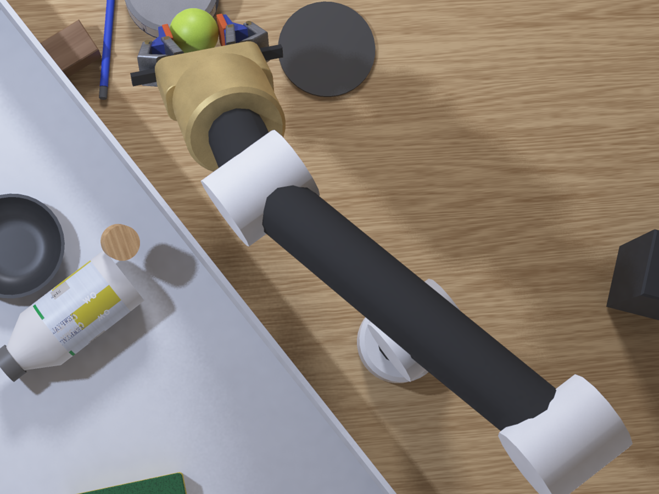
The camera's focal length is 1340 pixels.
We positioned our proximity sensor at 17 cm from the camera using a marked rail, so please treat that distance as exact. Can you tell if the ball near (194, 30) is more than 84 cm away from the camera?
yes
